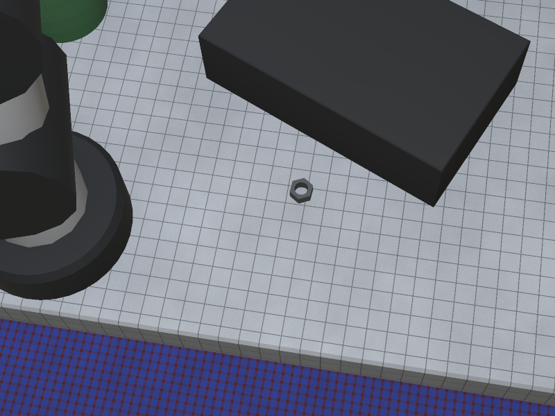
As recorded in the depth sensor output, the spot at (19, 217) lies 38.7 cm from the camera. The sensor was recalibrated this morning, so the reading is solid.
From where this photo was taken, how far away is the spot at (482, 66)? Approx. 45.3 cm.
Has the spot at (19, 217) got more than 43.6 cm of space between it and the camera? No.
